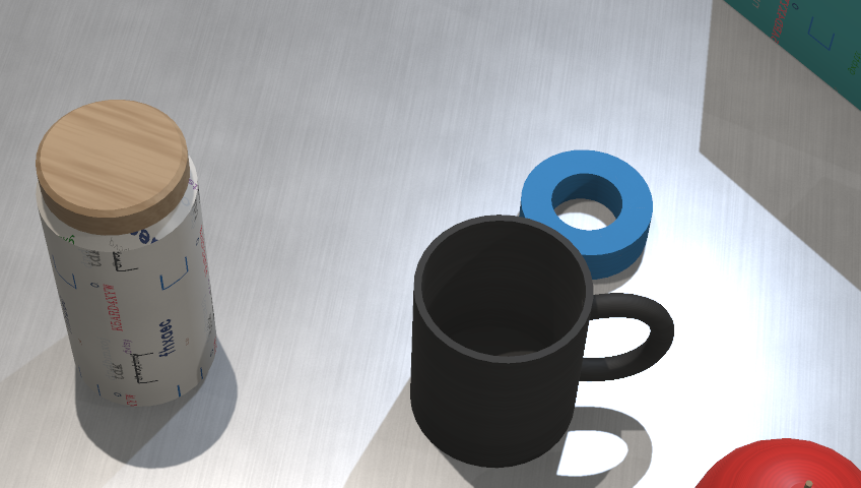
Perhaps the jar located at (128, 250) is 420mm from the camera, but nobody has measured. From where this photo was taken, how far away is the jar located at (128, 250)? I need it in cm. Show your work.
Physical span ≈ 6.0 cm
Edge pixels: (51, 268), (204, 237)
Apparent span = √((204 - 51)² + (268 - 237)²) = 156 px
Focal length ≈ 1870 px
Distance from the camera = focal length × physical span / apparent span = 1870 × 6.0 / 156 = 71.9 cm
